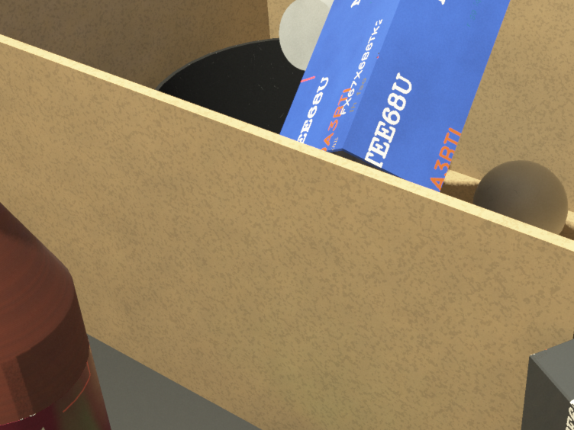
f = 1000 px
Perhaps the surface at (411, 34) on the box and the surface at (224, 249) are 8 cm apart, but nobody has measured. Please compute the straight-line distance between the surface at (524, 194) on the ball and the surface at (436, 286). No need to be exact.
25 cm
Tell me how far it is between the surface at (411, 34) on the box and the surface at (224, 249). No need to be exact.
15 cm
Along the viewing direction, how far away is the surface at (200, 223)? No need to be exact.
53 cm
